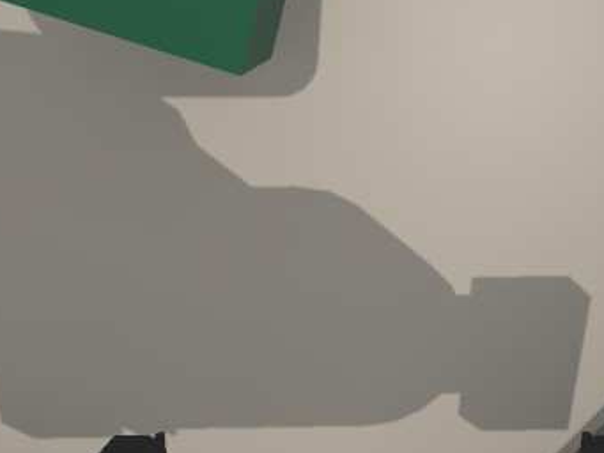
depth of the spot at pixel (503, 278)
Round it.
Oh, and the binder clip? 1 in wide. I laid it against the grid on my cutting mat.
4 in
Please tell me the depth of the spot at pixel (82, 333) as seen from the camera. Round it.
5 in
